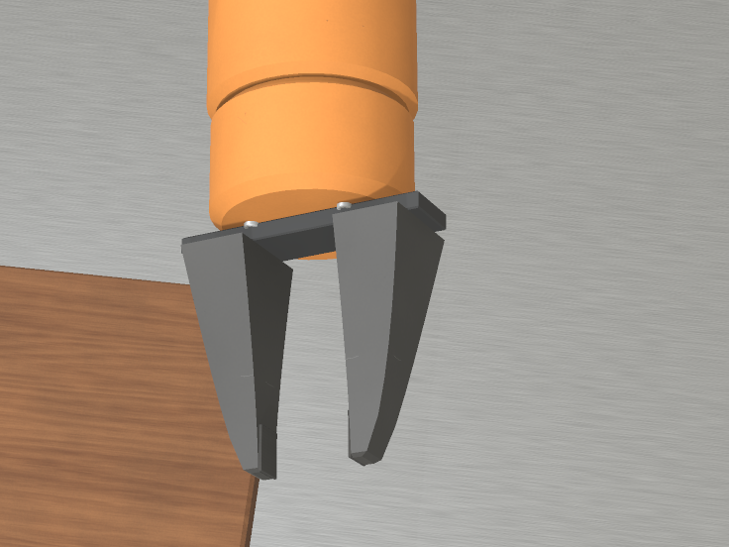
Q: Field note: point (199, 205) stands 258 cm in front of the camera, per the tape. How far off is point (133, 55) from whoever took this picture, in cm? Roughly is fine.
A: 268
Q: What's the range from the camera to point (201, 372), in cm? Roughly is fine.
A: 153
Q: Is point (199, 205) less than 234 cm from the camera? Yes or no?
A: No.
